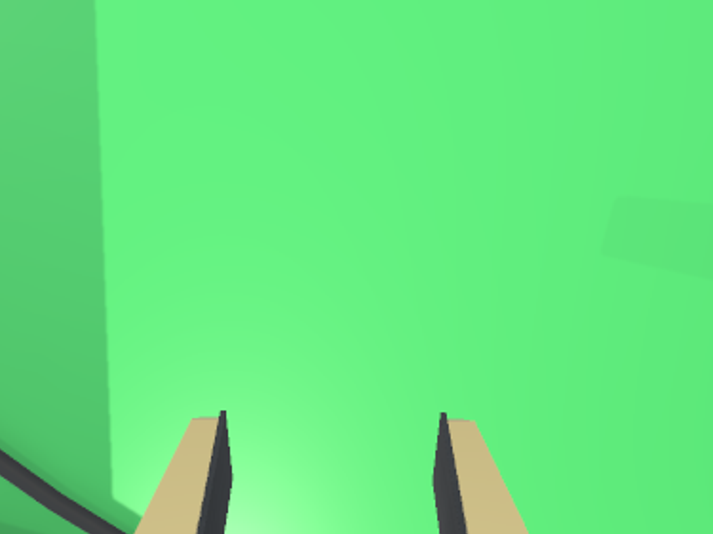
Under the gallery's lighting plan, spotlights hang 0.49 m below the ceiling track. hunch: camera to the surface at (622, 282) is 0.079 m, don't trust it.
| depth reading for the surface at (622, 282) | 0.173 m |
